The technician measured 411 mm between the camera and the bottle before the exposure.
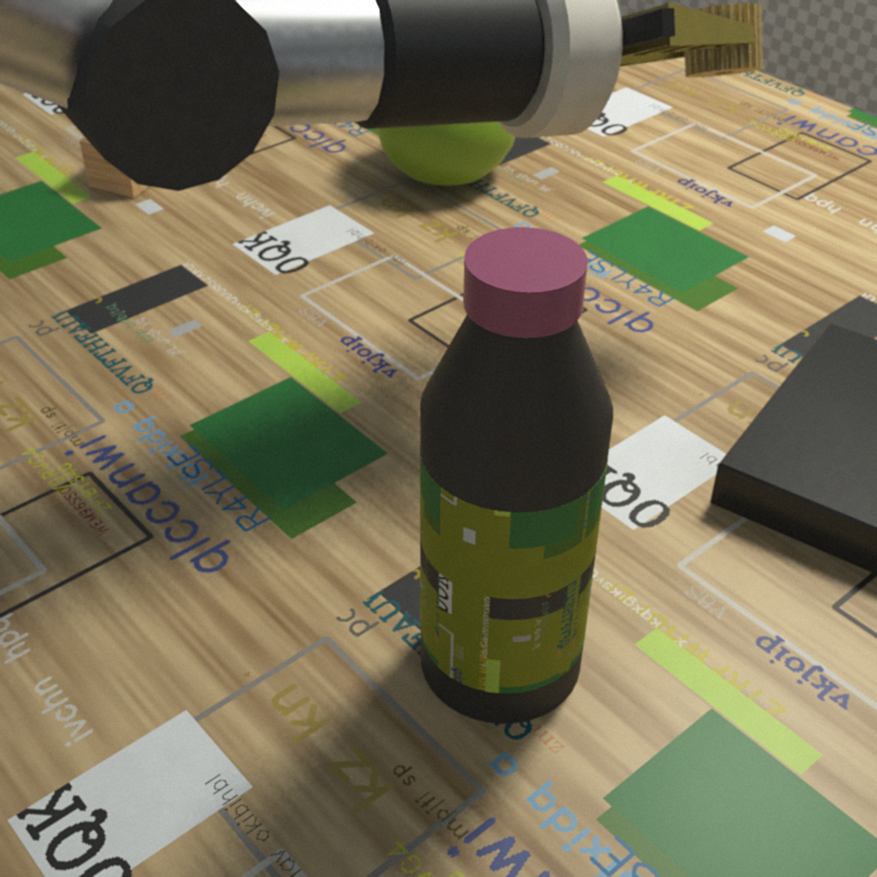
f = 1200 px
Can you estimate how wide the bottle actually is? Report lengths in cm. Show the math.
Distance from the camera ≈ 41.1 cm (as stated)
Edge pixels: (420, 475), (605, 475)
Size in the image = 605 - 420 = 185 px
Physical size = distance from the camera × size in the image / focal length = 41.1 × 185 / 1200 = 6.3 cm
